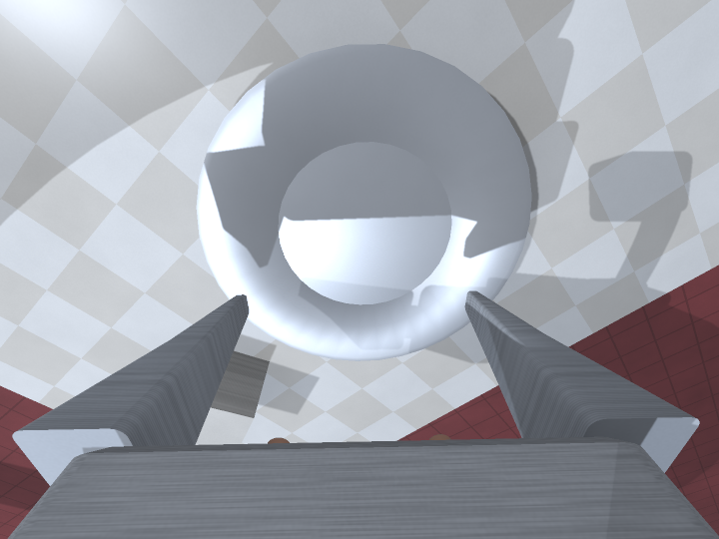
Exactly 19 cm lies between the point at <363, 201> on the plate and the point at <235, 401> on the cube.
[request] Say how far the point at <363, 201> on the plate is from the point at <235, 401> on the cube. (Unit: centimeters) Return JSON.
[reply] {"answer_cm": 19}
